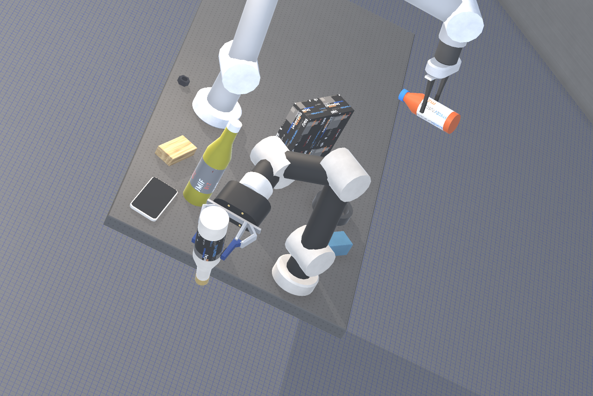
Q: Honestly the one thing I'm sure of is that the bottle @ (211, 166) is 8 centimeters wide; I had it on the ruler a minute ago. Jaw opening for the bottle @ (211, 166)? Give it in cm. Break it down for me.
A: Actual span ≈ 8.0 cm, as given
Answer: 8.0 cm
